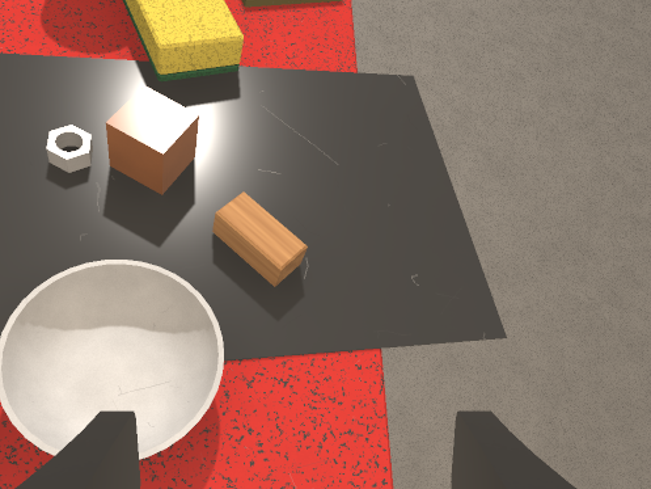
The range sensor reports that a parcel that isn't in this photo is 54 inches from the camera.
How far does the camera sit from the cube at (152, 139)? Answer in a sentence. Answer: The depth is 14 inches.
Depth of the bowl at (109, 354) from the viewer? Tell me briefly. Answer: Approximately 12 inches.
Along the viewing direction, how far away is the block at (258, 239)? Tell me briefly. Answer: Close to 14 inches.
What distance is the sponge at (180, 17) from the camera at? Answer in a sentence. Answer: The camera is 17 inches from the sponge at (180, 17).
